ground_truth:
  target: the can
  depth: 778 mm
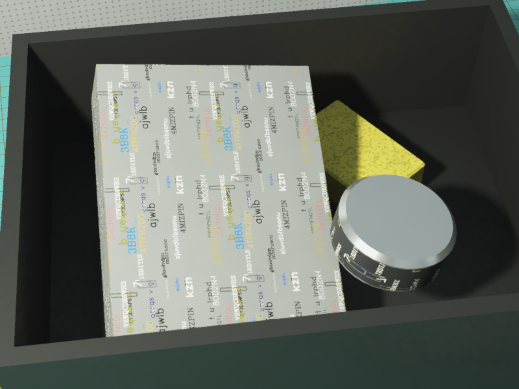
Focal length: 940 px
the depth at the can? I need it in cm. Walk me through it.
Distance from the camera = 77.8 cm, as given
There's nothing to calculate: the depth is 77.8 cm.
